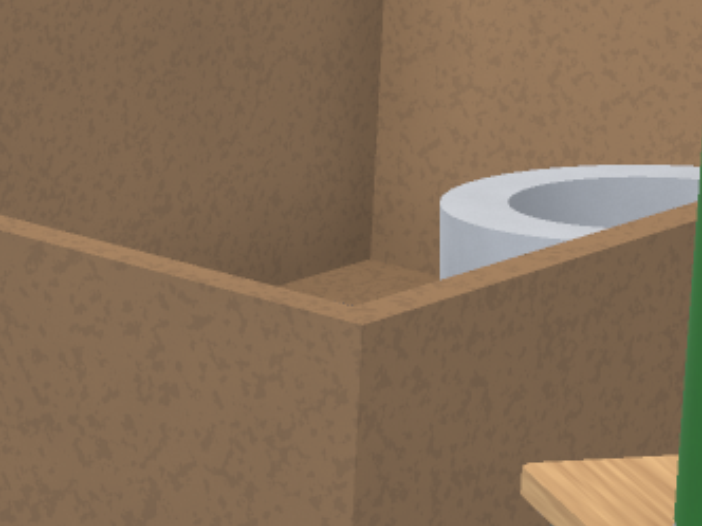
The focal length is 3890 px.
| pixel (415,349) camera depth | 851 millimetres |
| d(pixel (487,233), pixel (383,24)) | 262 millimetres |
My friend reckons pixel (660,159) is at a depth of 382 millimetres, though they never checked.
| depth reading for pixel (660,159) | 1251 millimetres |
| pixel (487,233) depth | 1060 millimetres |
